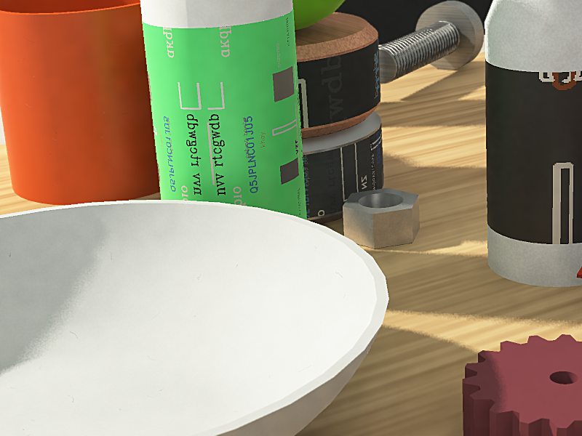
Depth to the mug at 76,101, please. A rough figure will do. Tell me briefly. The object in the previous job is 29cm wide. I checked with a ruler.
The camera is 49cm from the mug at 76,101.

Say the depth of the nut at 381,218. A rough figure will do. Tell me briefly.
The depth is 44cm.

